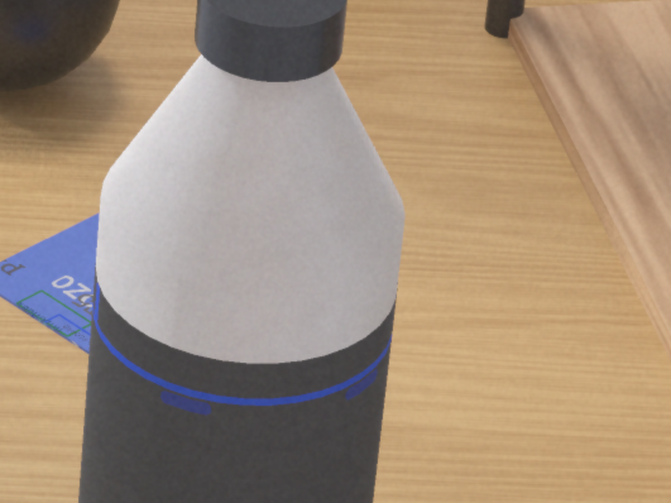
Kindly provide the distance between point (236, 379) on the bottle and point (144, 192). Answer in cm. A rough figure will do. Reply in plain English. I get 4 centimetres.
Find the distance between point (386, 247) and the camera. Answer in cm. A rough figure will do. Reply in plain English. Somewhere near 102 centimetres.
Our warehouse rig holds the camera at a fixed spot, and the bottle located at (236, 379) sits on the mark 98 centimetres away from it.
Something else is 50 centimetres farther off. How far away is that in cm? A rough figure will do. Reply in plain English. It works out to 148 centimetres.
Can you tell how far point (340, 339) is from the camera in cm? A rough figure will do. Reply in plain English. The camera is 98 centimetres from point (340, 339).
